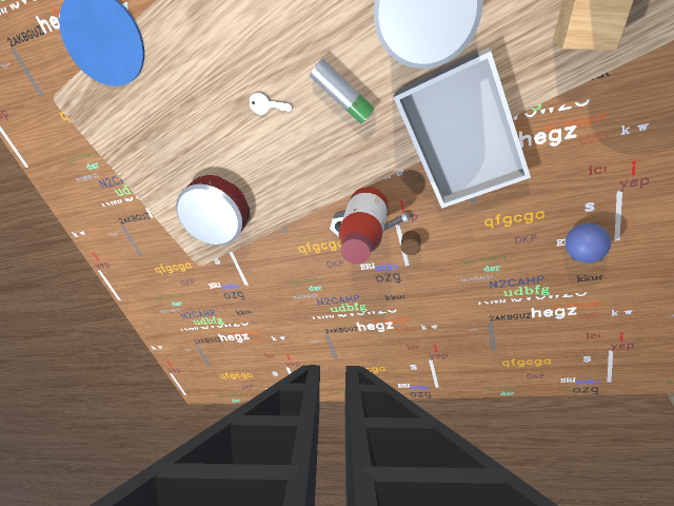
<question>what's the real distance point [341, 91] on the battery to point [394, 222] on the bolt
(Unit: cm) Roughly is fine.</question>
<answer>16</answer>
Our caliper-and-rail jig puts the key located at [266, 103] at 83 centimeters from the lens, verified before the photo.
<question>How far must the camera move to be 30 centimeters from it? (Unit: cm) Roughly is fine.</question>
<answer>53</answer>
